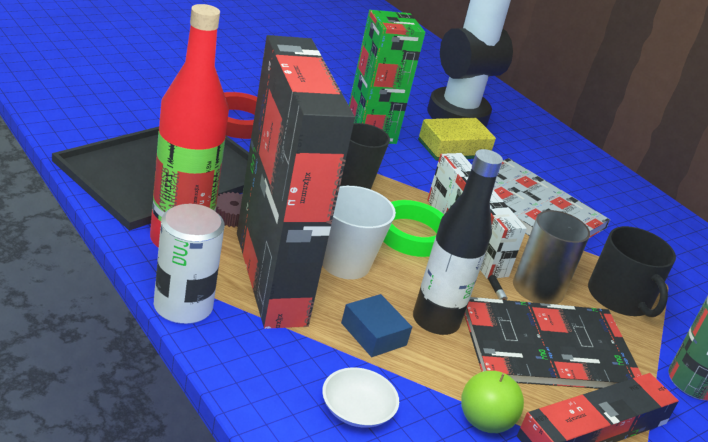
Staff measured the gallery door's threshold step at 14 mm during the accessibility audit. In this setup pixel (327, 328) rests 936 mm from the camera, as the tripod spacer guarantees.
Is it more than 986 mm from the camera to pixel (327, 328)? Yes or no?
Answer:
No.
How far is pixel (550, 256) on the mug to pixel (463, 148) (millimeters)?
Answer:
323 mm.
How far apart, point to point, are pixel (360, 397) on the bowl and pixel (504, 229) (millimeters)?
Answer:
286 mm.
